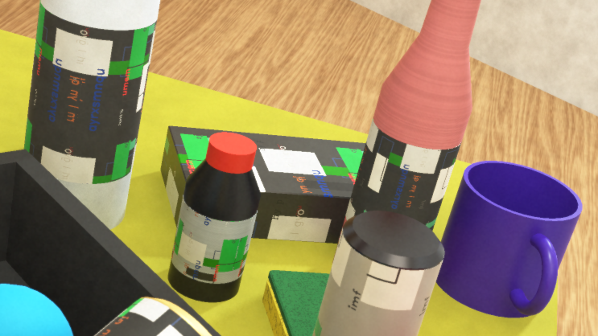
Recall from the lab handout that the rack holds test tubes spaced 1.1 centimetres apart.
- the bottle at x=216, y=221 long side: 11 centimetres.
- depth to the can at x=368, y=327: 57 centimetres.
